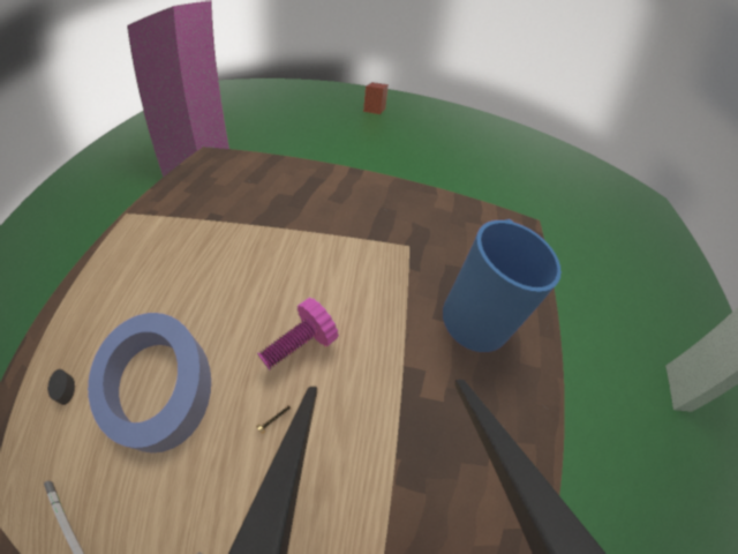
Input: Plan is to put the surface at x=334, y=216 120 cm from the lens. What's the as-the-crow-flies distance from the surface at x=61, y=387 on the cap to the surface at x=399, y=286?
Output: 34.2 cm
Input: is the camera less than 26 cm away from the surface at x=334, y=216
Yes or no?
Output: no
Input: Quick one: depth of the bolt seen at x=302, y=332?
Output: 20.5 cm
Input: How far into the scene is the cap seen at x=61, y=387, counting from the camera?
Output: 14.6 cm
